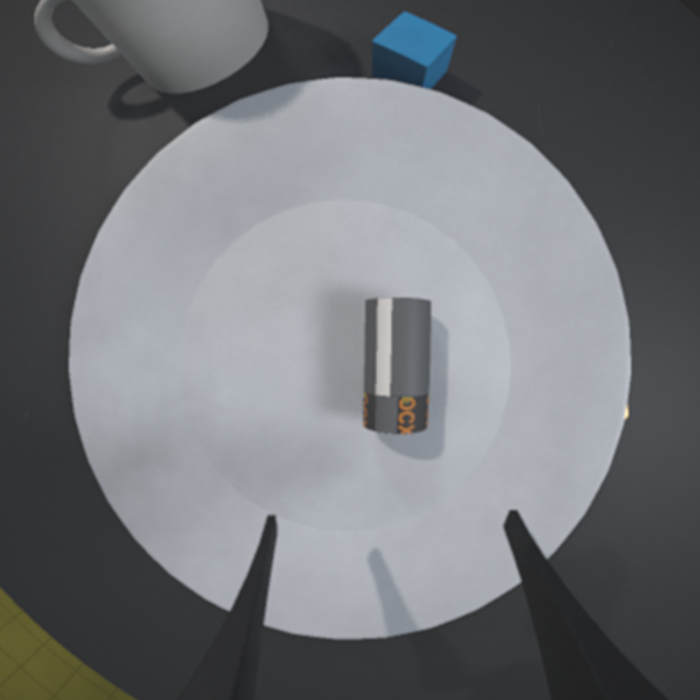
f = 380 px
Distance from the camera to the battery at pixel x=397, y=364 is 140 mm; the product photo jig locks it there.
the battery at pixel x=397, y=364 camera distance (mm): 140
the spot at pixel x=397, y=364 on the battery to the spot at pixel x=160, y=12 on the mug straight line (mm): 190
